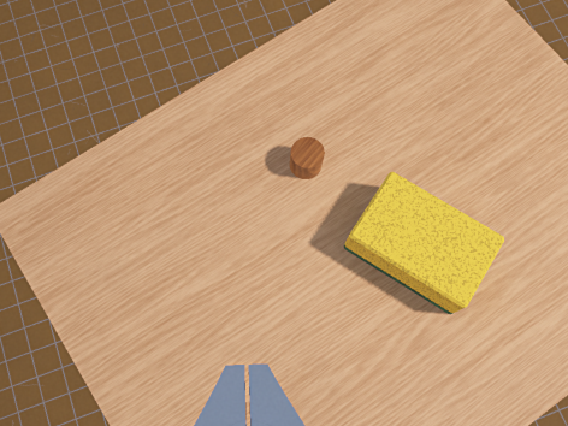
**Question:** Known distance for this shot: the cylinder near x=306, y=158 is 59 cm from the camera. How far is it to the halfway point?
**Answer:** It works out to 29.5 cm.

